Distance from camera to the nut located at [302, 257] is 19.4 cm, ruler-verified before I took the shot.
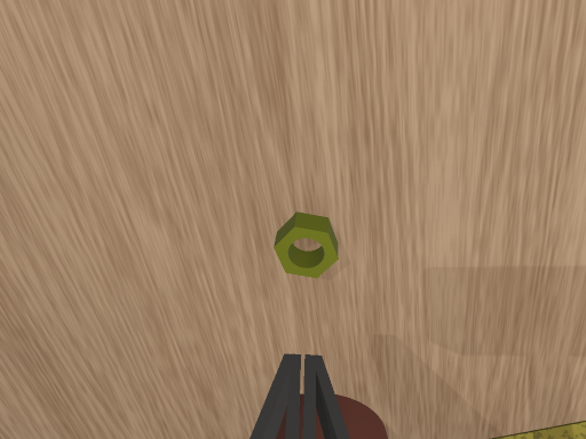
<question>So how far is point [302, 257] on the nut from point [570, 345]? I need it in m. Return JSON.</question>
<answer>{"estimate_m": 0.14}</answer>
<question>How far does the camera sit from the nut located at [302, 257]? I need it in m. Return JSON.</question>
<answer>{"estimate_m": 0.194}</answer>
